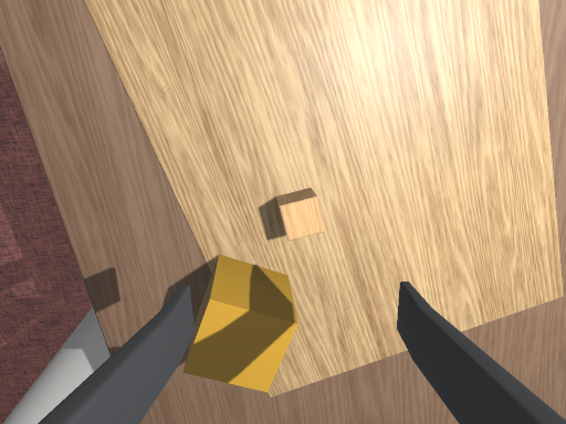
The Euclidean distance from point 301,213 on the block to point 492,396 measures 0.149 meters.
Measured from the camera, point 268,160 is 0.236 meters away.
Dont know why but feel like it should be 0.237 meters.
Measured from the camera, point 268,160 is 0.236 meters away.
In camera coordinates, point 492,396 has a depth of 0.088 meters.
